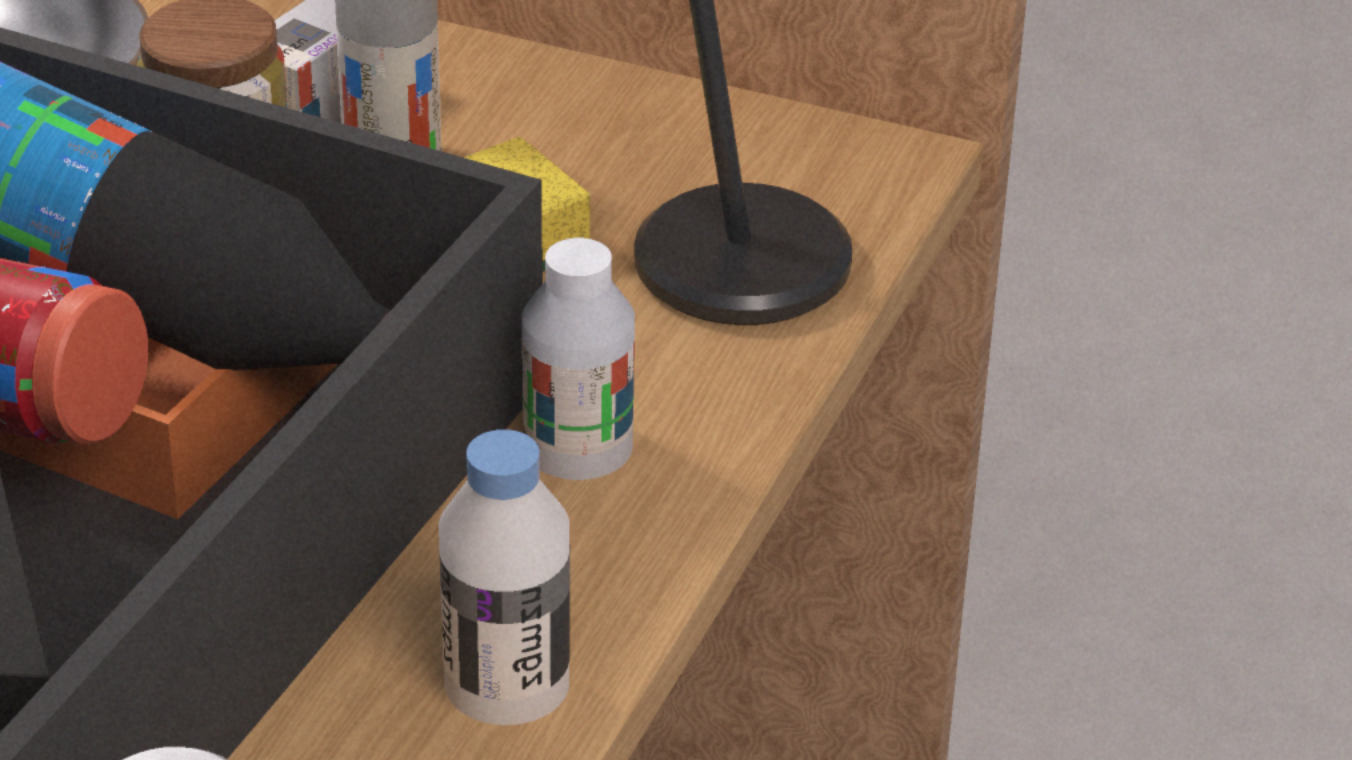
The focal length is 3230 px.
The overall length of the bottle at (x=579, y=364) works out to 0.12 metres.
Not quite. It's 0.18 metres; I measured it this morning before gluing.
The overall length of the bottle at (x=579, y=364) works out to 0.18 metres.
